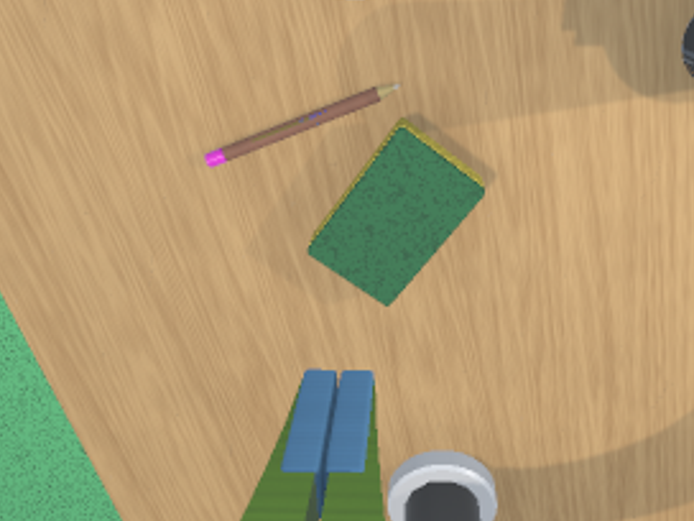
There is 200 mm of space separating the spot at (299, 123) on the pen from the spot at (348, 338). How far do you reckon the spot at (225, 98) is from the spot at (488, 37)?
About 203 mm
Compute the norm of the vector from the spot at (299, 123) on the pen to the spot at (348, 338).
200 mm
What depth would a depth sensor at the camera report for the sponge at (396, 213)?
About 529 mm
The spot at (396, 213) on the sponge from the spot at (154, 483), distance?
About 407 mm
